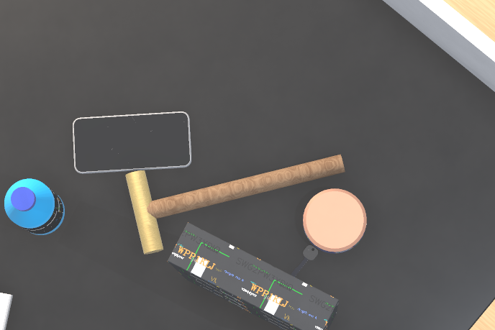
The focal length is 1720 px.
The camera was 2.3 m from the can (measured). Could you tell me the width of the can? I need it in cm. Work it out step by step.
Distance = 230.0 cm (given)
Edge pixels: (303, 221), (366, 221)
Size in pixels = 366 - 303 = 63 px
Actual size = distance · size in pixels / focal length = 230.0 · 63 / 1720 = 8.4 cm
